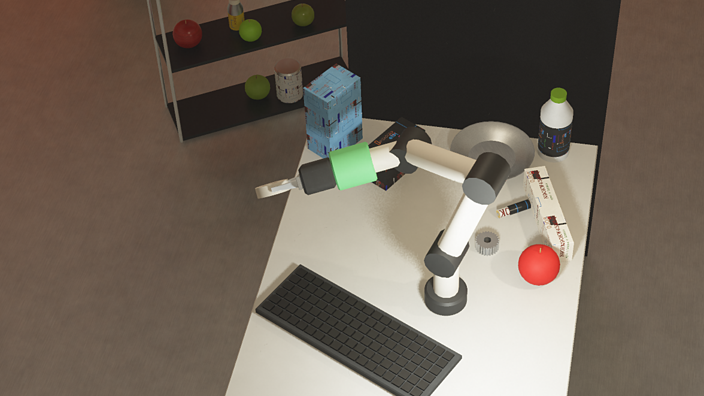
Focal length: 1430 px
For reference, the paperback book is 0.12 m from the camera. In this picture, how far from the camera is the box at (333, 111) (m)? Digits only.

2.74

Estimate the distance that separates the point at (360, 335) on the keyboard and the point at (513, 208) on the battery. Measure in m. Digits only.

0.41

